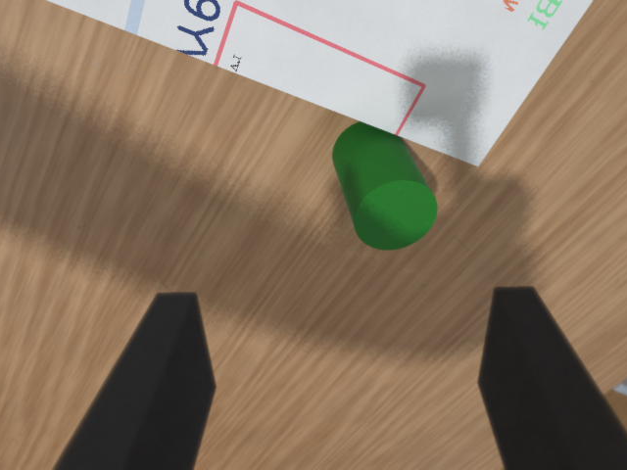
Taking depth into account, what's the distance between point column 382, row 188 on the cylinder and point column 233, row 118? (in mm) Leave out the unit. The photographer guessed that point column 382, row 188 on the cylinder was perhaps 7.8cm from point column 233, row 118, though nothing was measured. 85
